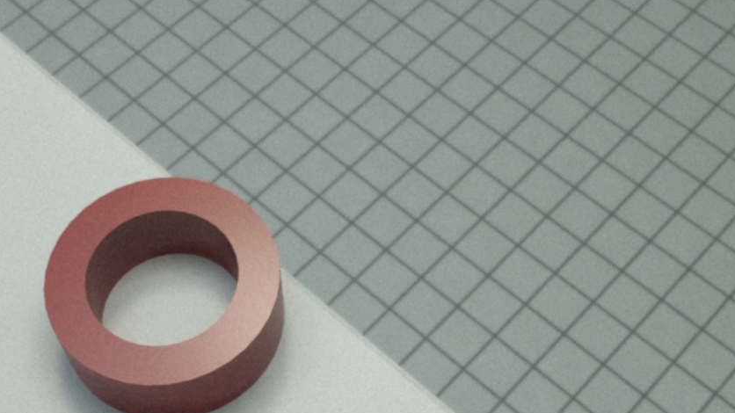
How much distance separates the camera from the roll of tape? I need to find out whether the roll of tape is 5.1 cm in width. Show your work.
True size ≈ 4.8 cm
Edge pixels: (64, 350), (274, 245)
Size in the image = √((274 - 64)² + (350 - 245)²) = 235 px
Focal length ≈ 1140 px
Depth = focal length · true size / size in the image = 1140 · 4.8 / 235 = 23.3 cm
